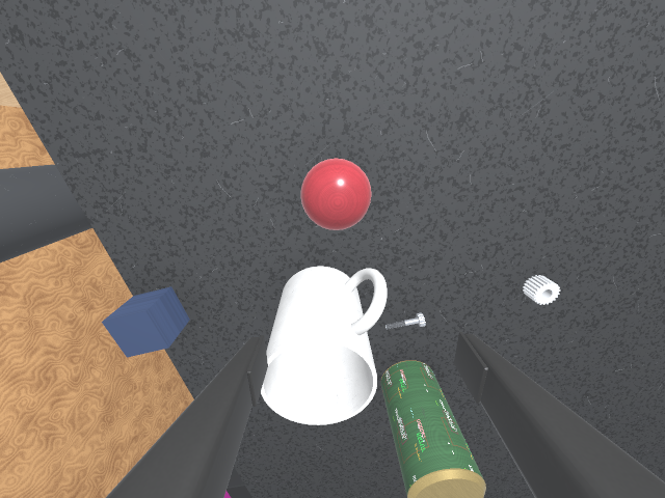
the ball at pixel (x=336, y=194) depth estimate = 19 centimetres.
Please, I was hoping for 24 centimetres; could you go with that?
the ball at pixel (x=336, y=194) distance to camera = 19 centimetres.
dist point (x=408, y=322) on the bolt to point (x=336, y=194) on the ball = 18 centimetres.
